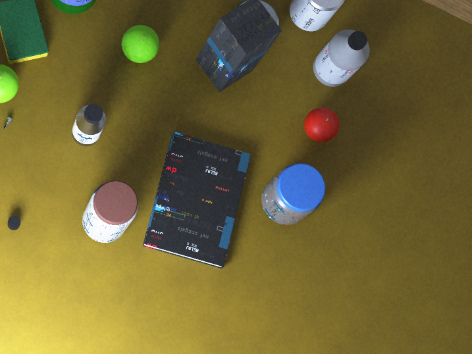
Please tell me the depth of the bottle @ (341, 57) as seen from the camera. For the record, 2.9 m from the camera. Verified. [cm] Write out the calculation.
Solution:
Distance = 290.0 cm, as given
There's nothing to calculate: the depth is 290.0 cm.
